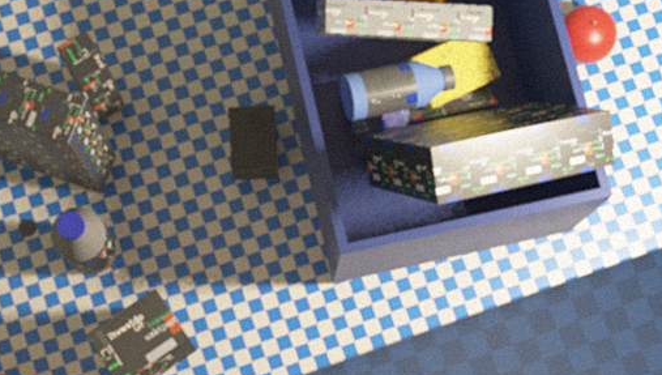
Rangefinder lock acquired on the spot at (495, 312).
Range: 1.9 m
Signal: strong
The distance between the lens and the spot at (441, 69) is 1.1 m.
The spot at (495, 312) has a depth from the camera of 1.9 m.
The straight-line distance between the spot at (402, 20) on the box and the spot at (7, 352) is 0.5 m.
